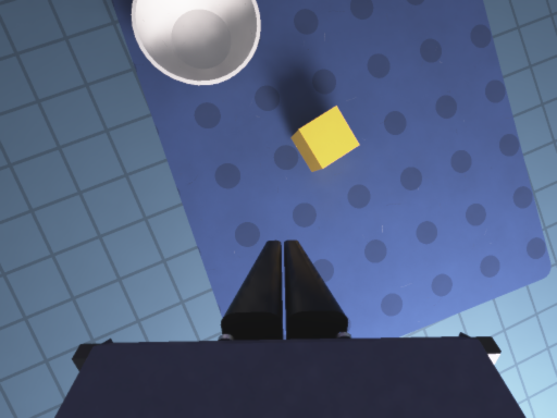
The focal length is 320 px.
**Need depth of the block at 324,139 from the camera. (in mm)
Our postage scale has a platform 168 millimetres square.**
264 millimetres

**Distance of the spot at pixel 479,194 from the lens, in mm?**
327 millimetres

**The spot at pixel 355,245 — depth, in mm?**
311 millimetres

